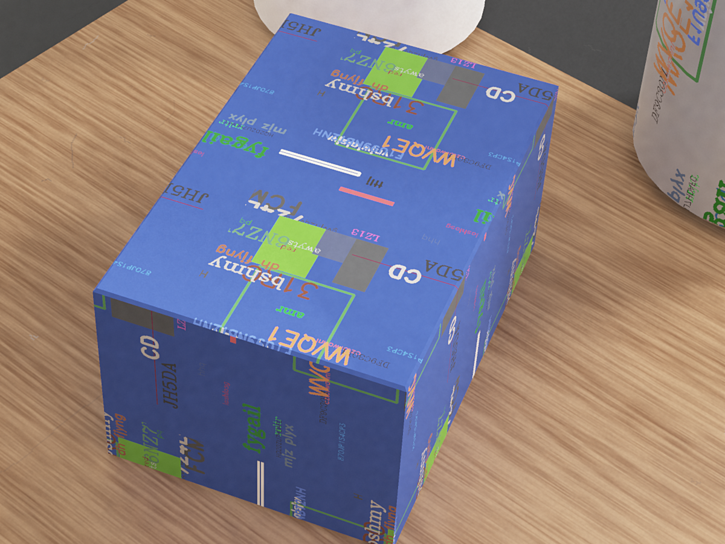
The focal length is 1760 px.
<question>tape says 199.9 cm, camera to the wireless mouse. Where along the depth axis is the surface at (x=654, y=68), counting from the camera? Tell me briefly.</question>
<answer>52 cm.</answer>
